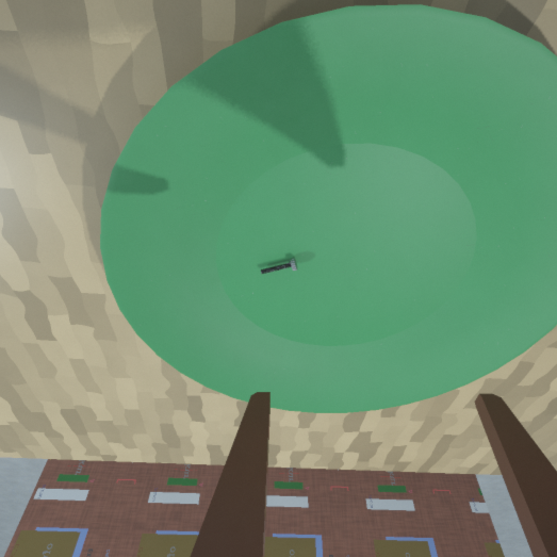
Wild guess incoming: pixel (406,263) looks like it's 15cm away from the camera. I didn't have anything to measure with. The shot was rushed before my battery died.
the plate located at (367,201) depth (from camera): 18.7cm
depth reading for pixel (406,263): 21.2cm
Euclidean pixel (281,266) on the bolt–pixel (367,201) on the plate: 5.7cm
